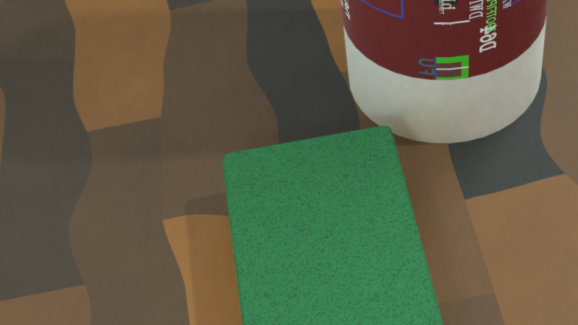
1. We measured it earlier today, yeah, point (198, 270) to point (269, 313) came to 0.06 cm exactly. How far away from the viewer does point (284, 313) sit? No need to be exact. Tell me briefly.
Somewhere near 0.4 meters.
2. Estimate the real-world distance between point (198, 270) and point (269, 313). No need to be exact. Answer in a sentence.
That 0.06 cm doesn't fit this picture. I'd estimate 0.06 meters.
